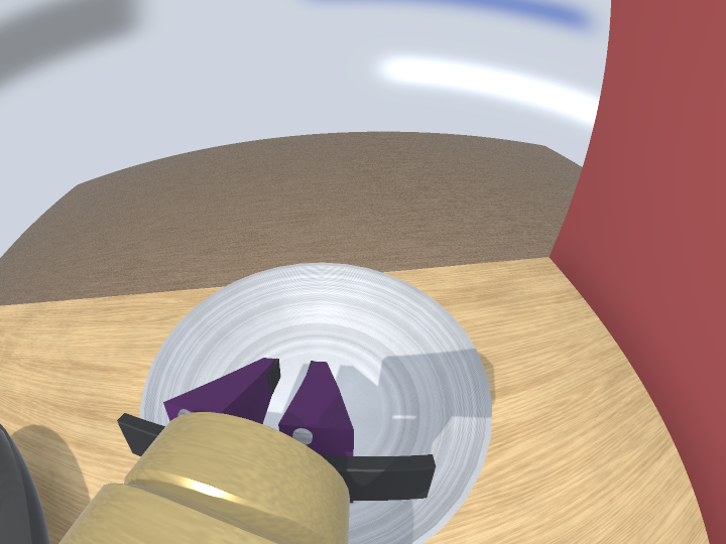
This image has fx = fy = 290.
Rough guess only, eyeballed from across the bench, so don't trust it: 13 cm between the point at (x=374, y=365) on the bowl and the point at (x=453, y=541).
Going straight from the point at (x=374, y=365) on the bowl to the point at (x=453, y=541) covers 11.8 cm.
